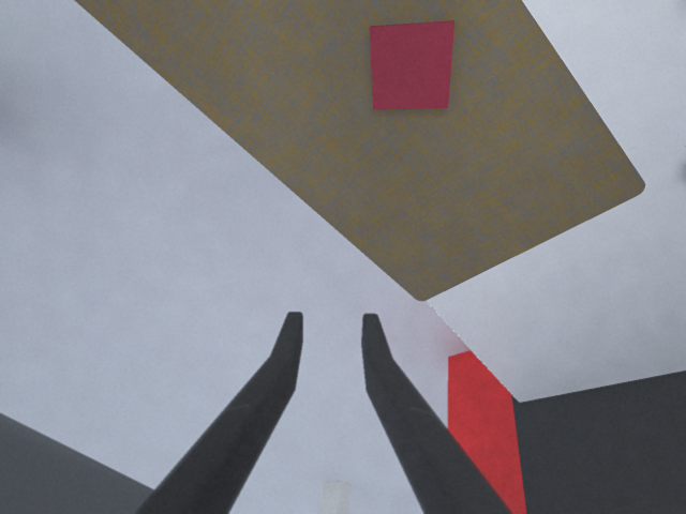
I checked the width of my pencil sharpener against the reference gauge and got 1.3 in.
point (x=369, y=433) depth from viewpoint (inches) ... 88.5
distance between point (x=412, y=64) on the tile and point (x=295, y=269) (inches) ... 46.8
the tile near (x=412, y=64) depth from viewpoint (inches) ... 13.8
